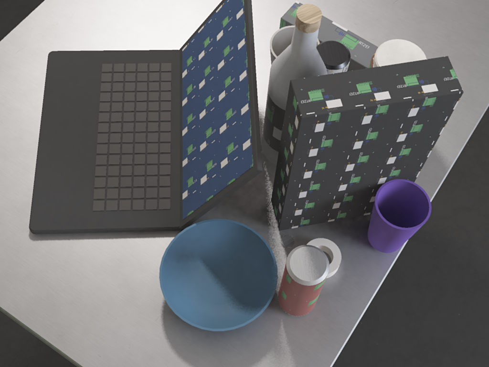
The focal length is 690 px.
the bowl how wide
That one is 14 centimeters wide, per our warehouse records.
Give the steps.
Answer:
Real size: about 14.0 cm (given)
So the width is 14.0 cm.
